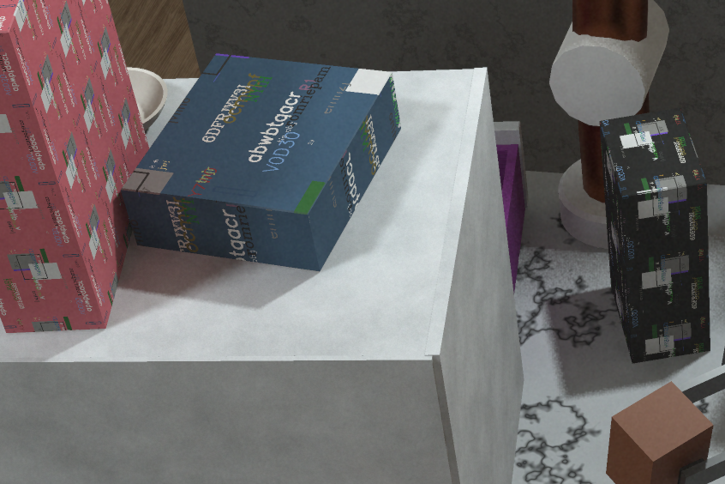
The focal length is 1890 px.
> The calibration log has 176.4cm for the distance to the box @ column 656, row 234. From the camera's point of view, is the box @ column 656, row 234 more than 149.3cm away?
yes
